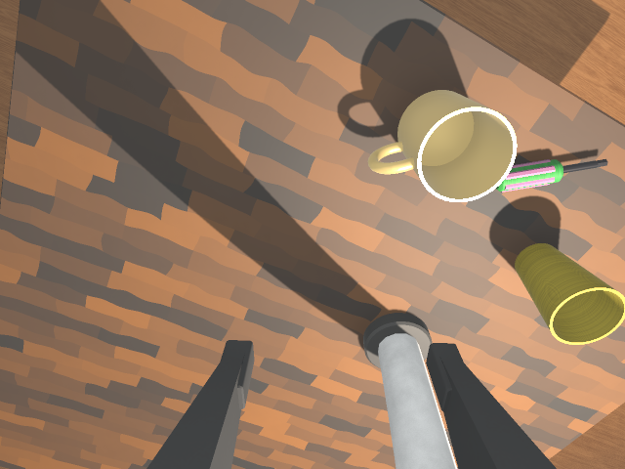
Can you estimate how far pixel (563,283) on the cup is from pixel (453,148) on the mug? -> 17.2 centimeters
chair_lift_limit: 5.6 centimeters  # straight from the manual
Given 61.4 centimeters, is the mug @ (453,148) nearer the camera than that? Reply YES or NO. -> YES
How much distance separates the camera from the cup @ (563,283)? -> 36.8 centimeters
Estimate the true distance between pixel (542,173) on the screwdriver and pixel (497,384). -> 33.9 centimeters
